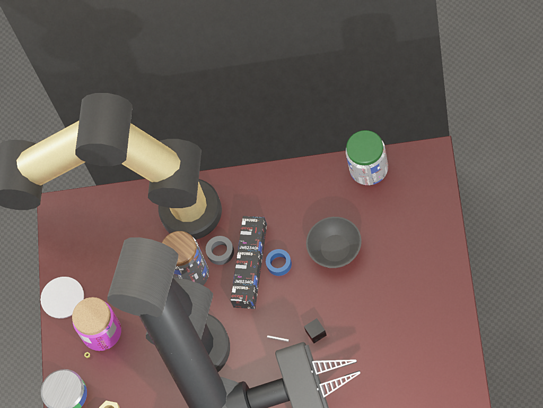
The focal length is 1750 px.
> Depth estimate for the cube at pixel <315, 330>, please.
That's 11 ft.
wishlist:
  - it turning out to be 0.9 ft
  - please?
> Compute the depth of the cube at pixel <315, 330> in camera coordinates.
The cube at pixel <315, 330> sits about 11 ft away.
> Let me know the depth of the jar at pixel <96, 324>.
11 ft.
